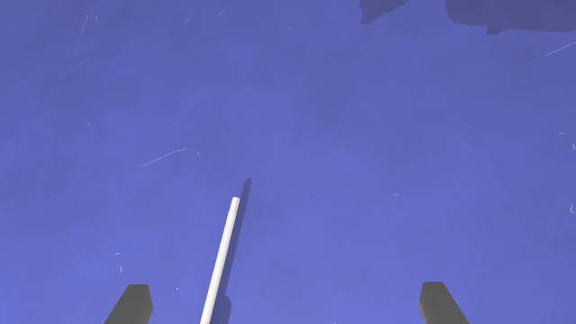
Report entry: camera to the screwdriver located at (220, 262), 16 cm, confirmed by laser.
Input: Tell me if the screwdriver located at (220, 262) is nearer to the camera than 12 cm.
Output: No
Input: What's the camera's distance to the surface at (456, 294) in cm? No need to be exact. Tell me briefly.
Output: 15 cm from the camera.
